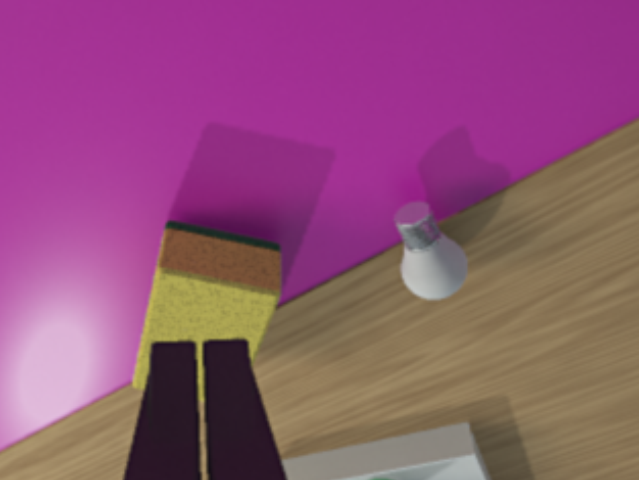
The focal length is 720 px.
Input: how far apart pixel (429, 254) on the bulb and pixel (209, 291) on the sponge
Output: about 0.103 m
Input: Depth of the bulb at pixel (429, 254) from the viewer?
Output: about 0.344 m
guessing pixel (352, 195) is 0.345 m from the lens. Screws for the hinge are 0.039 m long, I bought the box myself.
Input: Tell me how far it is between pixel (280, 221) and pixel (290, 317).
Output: about 0.066 m
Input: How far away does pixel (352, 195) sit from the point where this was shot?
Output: about 0.354 m
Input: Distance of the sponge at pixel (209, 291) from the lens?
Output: about 0.334 m
